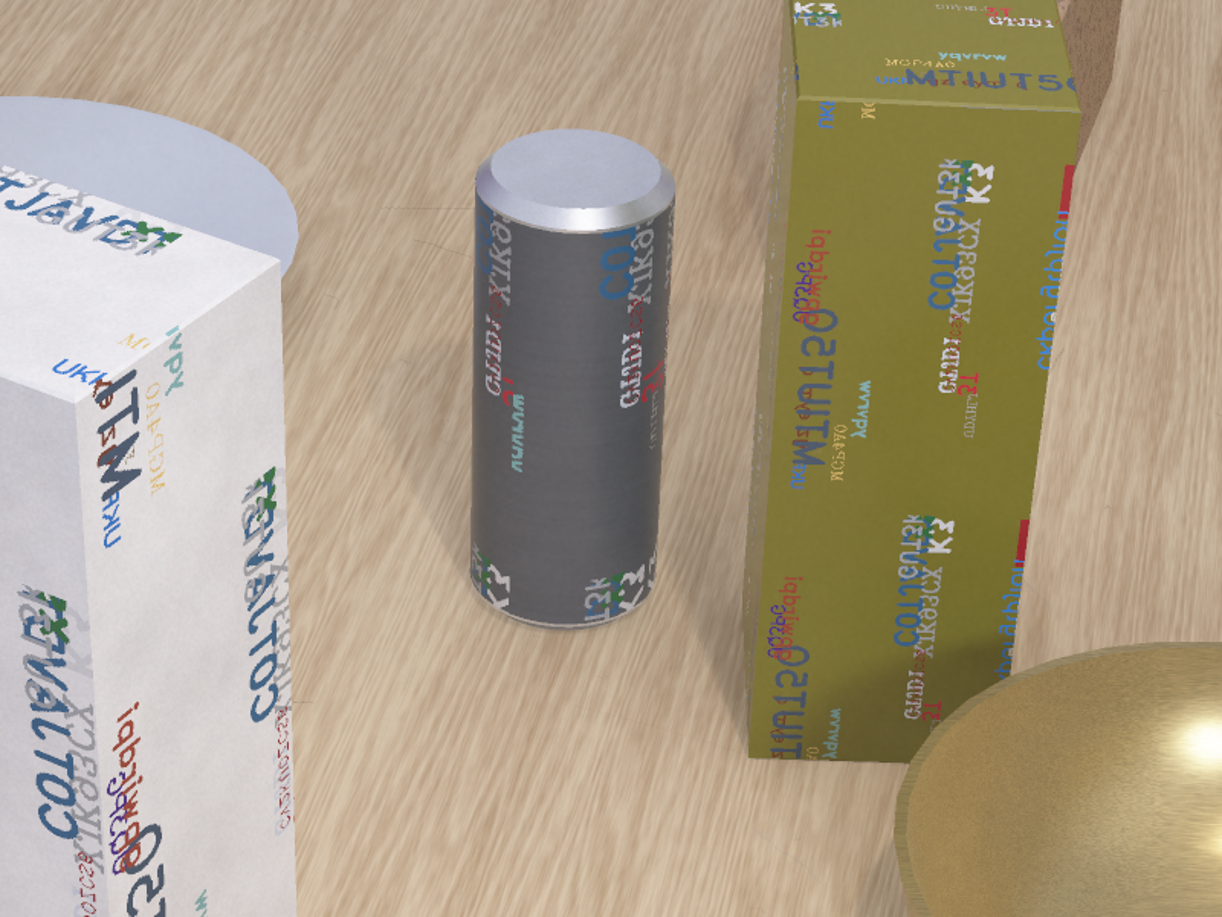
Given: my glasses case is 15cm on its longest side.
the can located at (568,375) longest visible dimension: 14cm
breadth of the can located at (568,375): 5cm
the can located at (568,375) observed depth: 91cm
